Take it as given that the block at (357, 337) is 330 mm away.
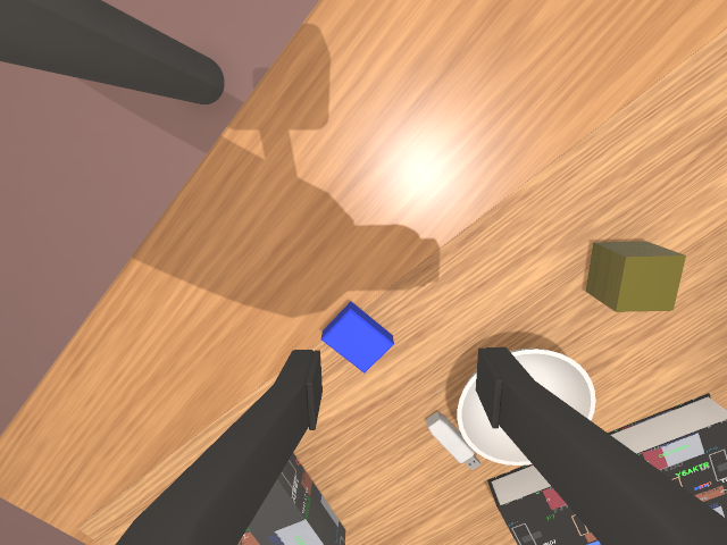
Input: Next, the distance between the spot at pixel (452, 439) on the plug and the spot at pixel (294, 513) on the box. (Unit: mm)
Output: 153
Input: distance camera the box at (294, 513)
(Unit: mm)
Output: 354
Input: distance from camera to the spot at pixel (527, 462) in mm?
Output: 356
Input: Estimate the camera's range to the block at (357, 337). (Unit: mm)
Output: 330
